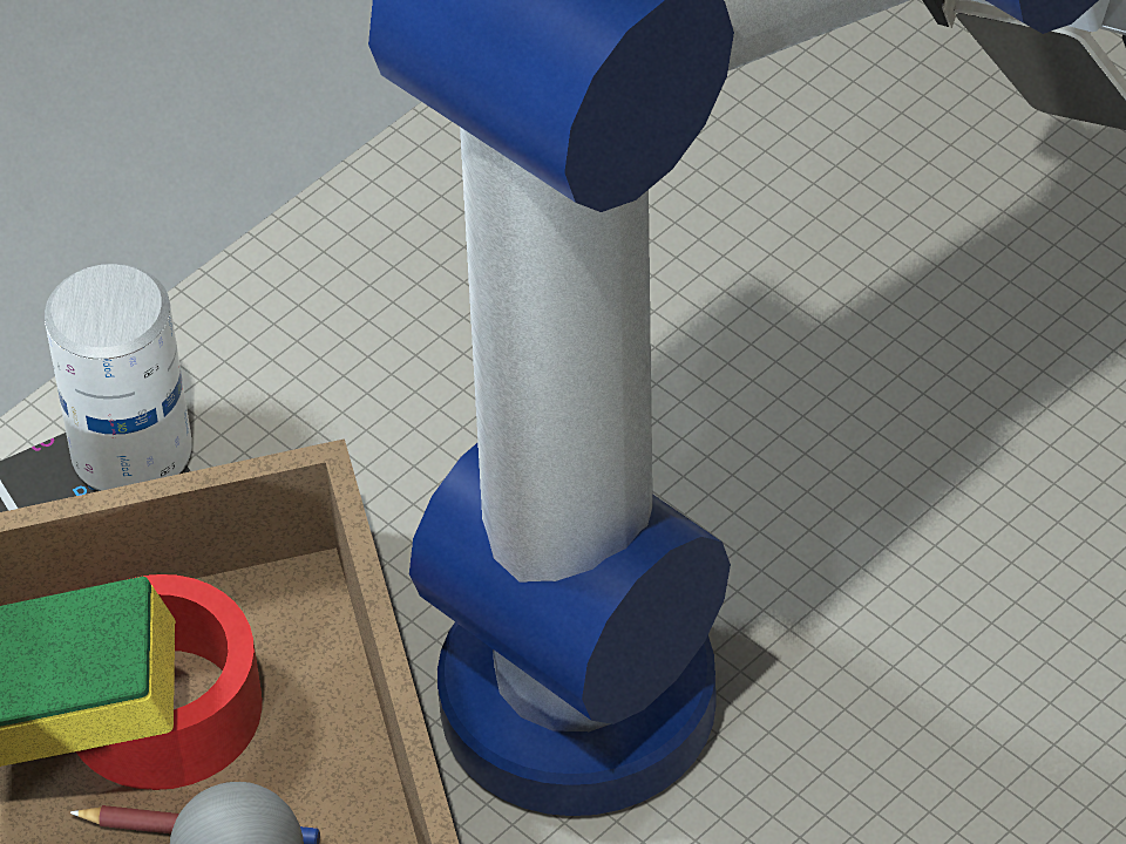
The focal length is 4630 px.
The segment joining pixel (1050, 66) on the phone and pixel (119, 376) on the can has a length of 0.52 m.
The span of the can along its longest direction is 0.12 m.
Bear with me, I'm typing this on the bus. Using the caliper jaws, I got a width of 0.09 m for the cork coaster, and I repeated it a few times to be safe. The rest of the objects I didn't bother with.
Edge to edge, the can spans 0.06 m.
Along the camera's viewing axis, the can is 2.41 m out.
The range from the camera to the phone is 2.43 m.
